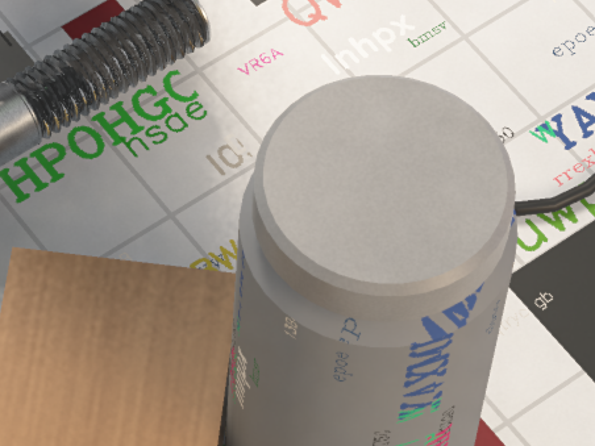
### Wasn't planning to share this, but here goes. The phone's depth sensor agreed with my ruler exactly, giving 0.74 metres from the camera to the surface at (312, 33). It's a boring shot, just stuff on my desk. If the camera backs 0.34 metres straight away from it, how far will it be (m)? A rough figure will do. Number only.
1.08

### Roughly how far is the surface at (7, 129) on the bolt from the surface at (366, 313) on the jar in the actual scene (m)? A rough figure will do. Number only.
0.15

